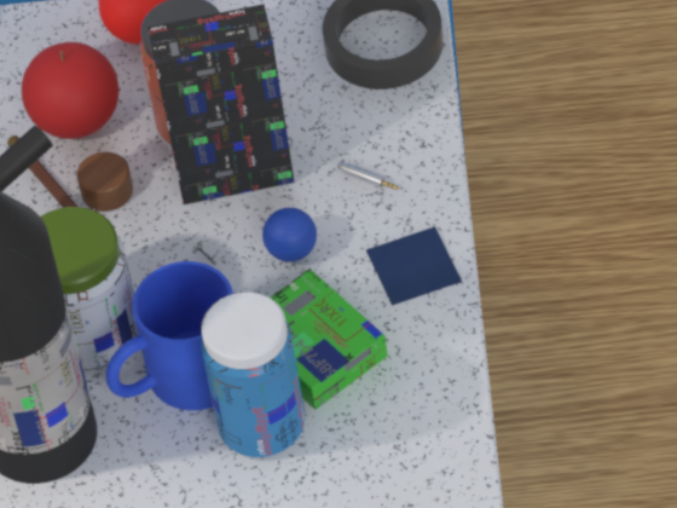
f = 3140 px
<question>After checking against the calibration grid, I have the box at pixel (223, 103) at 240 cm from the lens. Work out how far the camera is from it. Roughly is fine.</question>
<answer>240 cm.</answer>
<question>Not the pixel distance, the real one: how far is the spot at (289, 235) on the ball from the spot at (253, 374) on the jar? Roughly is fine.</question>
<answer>Roughly 20 cm.</answer>
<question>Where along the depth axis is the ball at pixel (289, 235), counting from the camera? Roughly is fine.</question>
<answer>Roughly 241 cm.</answer>
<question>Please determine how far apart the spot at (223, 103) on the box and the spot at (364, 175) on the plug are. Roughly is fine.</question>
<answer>Roughly 14 cm.</answer>
